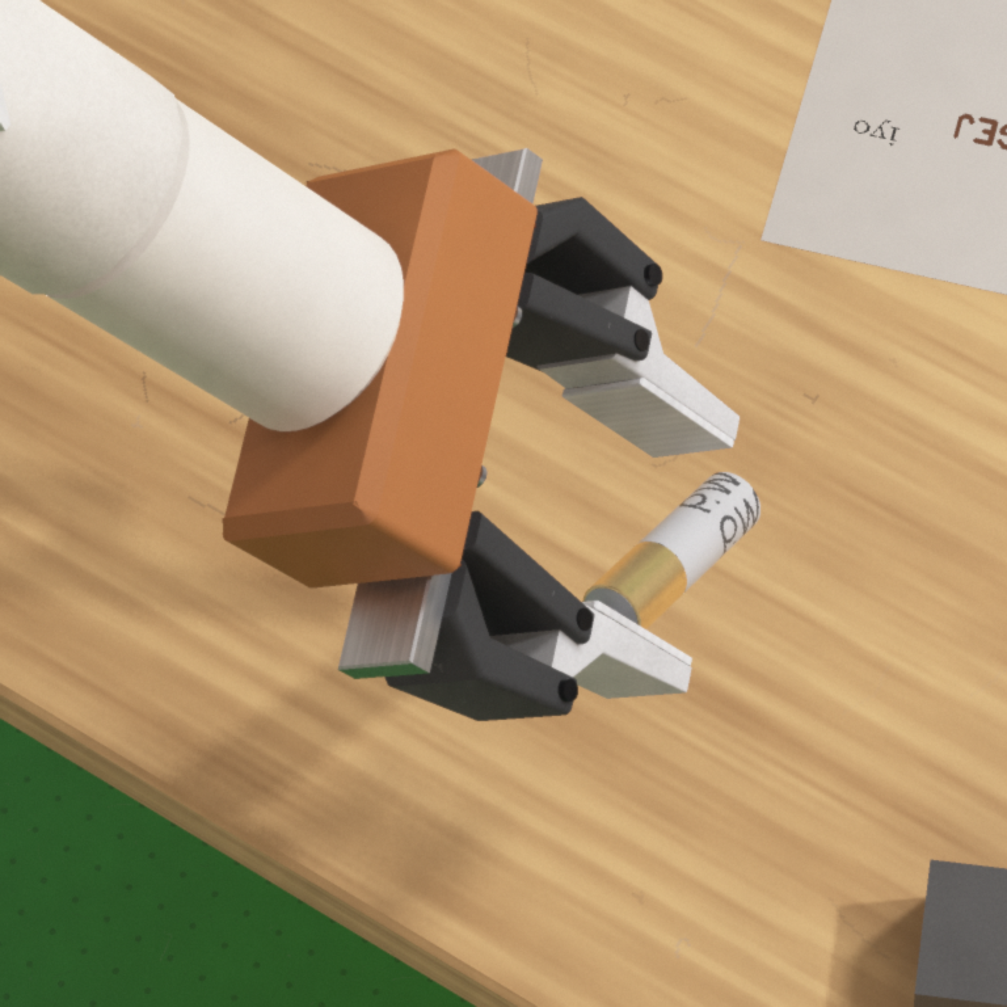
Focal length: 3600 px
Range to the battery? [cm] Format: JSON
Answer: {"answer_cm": 74.9}
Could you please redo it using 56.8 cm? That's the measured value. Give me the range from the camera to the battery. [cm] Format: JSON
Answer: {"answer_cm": 56.8}
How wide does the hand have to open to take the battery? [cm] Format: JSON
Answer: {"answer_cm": 1.1}
